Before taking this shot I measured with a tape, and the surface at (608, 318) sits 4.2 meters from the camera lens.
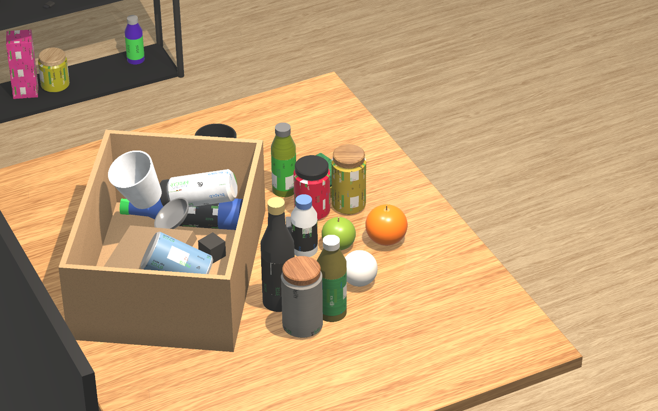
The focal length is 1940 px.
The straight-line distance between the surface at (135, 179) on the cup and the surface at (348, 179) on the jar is 0.37 meters.
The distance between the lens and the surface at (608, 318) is 4.2 meters.
